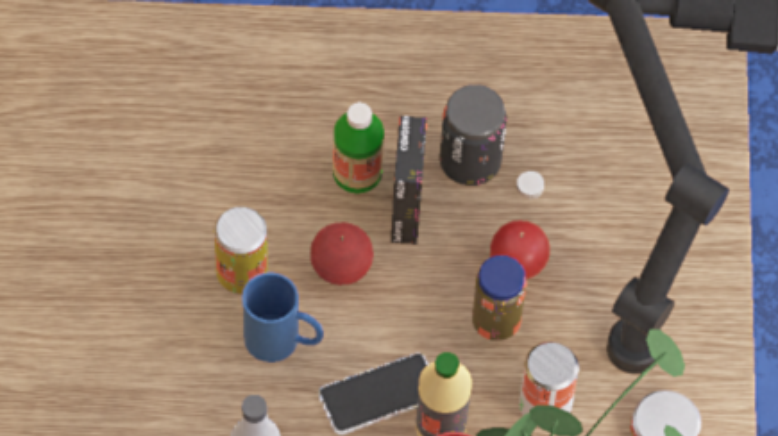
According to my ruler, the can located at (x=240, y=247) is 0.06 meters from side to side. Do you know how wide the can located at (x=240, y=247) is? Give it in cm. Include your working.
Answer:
Actual size ≈ 6.0 cm (as stated)
There's nothing to calculate: the width is 6.0 cm.
